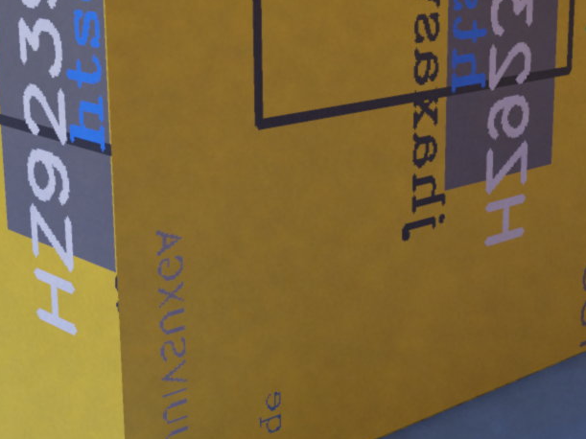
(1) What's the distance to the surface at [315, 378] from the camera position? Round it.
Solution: 6 inches.
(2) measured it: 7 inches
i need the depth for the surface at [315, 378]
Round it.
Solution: 7 inches.
